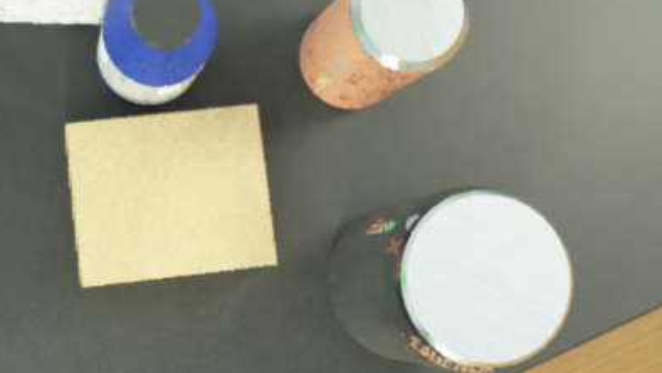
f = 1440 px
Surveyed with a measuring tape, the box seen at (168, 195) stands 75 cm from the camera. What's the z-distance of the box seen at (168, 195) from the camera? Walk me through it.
Distance from the camera = 75.0 cm (your figure)
No estimate is needed, so the answer is 75.0 cm.
